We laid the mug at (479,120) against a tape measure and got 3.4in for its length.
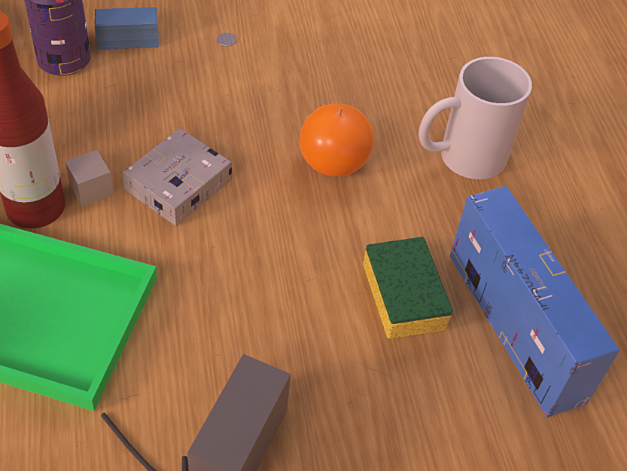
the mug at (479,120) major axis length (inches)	3.4
